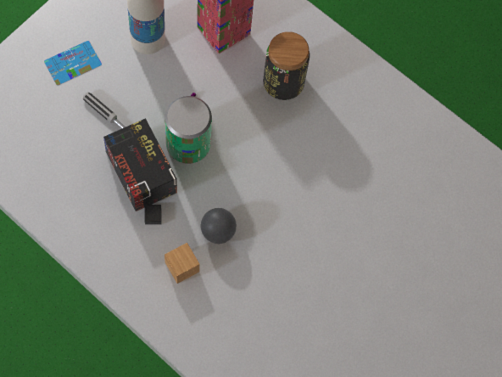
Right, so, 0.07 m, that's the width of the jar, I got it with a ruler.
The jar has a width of 0.07 m.
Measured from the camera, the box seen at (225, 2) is 2 m away.
